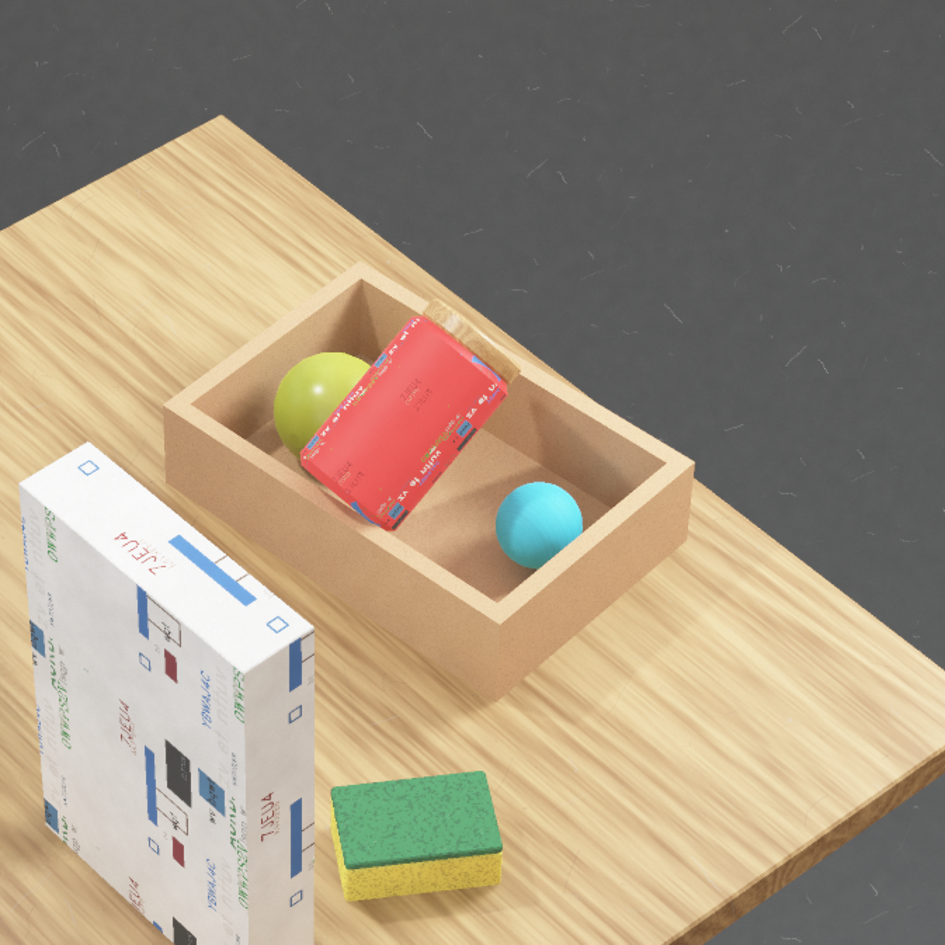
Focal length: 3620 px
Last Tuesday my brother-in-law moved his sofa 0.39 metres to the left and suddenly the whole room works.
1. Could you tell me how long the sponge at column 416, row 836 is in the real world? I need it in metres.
0.1 metres
